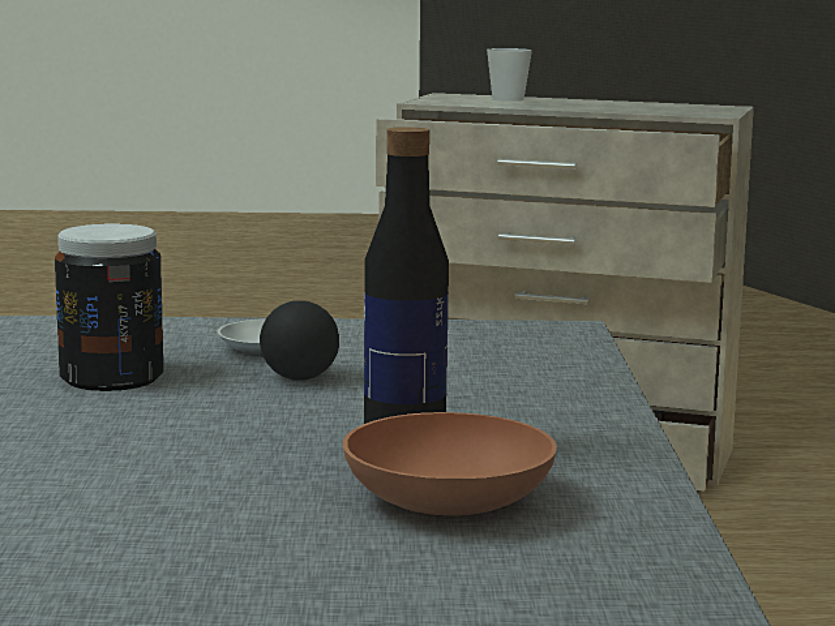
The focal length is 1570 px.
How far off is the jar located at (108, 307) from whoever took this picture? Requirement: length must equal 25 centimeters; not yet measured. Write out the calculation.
Physical size: about 13.7 cm
Edges: (107, 224), (111, 390)
Size in pixels = sqrt((111 - 107)^2 + (390 - 224)^2) = 166 px
Distance from the camera = focal length * physical size / size in pixels = 1570 * 13.7 / 166 = 129.6 cm
